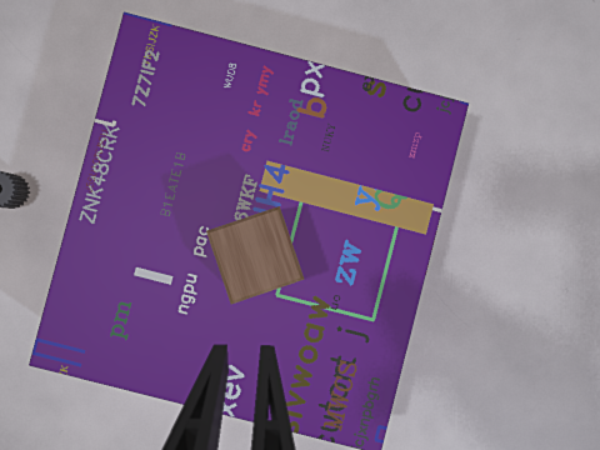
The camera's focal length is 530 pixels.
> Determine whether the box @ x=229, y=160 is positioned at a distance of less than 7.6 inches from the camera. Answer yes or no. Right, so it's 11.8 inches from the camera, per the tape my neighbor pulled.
No
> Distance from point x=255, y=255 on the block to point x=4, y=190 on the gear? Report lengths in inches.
7.5
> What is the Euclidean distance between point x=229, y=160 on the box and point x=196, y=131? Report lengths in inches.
1
